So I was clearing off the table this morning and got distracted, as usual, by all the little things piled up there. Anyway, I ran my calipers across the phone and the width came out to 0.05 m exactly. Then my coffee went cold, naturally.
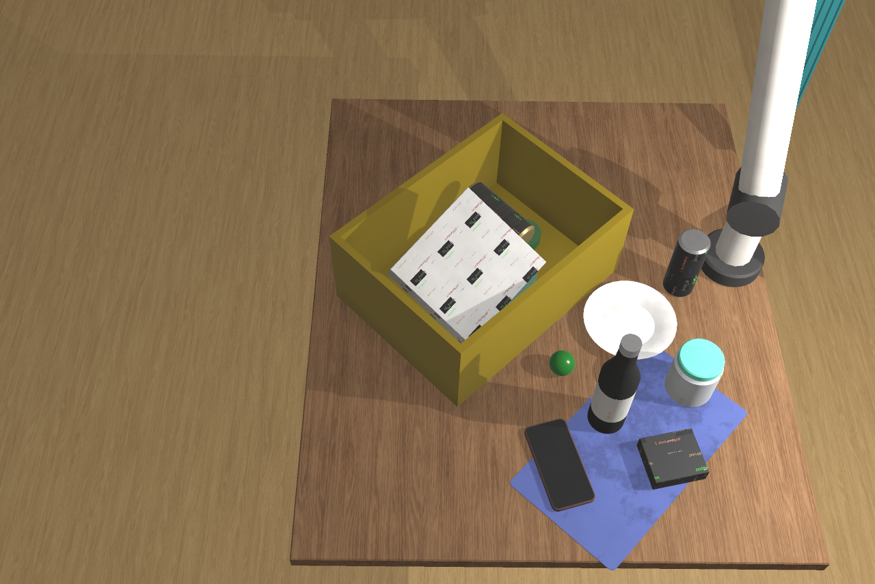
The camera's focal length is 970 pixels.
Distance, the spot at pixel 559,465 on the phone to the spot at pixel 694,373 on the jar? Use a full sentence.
Going straight from the spot at pixel 559,465 on the phone to the spot at pixel 694,373 on the jar covers 0.18 m.
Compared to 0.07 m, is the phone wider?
no
